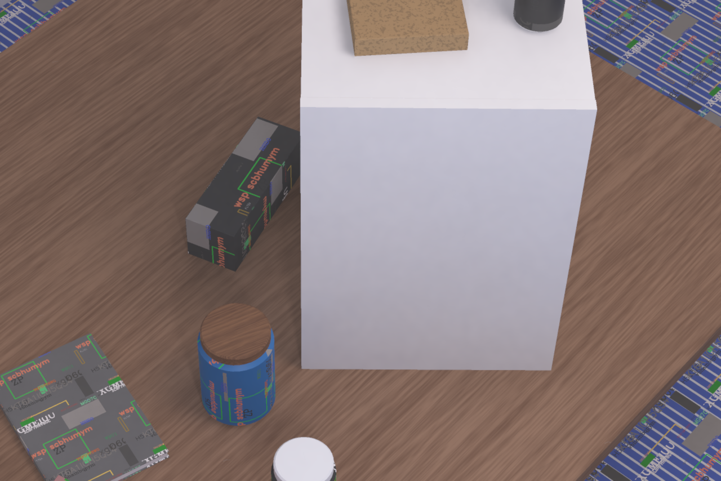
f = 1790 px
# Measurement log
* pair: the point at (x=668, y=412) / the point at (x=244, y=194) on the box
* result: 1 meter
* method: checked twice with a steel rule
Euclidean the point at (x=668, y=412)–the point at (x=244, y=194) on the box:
1 meter
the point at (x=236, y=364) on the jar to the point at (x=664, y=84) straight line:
1.63 meters
